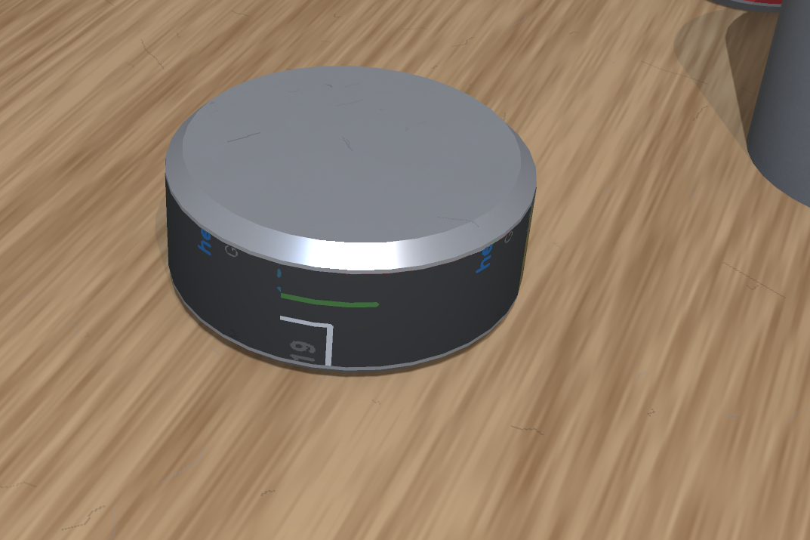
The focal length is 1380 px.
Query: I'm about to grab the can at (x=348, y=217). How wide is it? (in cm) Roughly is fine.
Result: 8
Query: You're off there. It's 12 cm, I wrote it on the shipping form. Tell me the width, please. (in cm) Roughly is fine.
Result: 12
